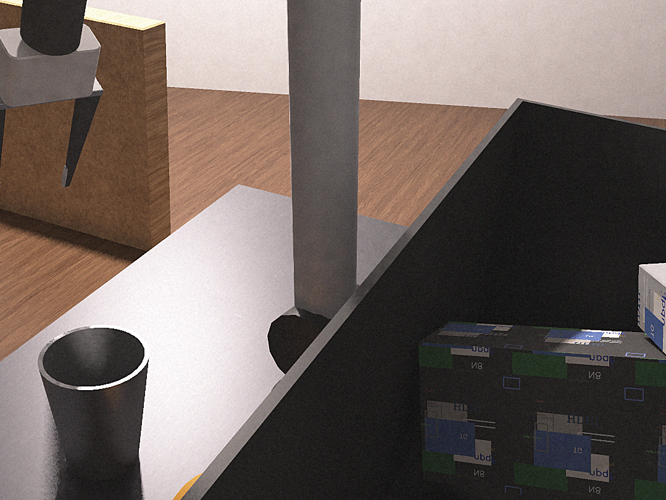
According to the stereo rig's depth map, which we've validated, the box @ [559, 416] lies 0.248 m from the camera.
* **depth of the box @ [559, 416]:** 0.248 m
